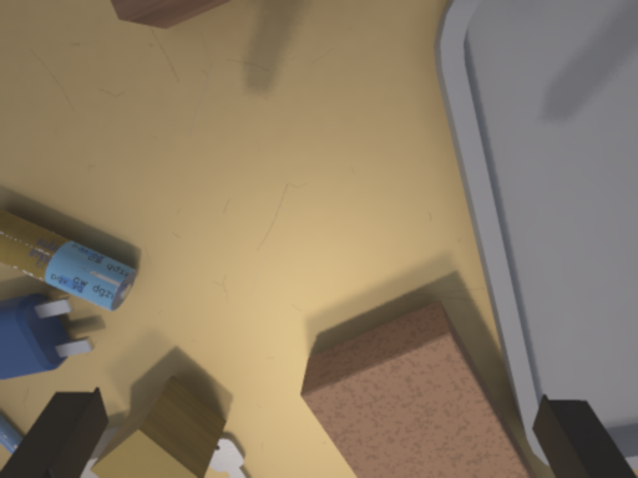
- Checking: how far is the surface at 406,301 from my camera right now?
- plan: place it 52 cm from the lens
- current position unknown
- Approximately 20.6 cm.
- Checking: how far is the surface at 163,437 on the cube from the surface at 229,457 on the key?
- Approximately 5.3 cm.
